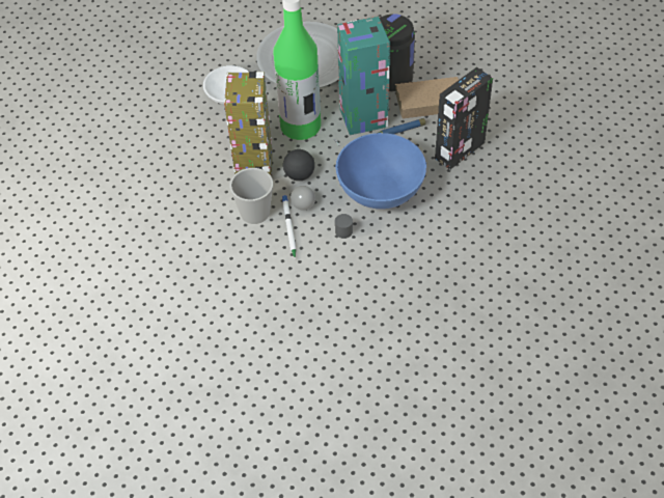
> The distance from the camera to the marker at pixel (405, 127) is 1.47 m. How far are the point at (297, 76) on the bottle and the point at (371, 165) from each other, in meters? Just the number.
0.16
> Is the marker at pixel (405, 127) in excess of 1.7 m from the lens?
no
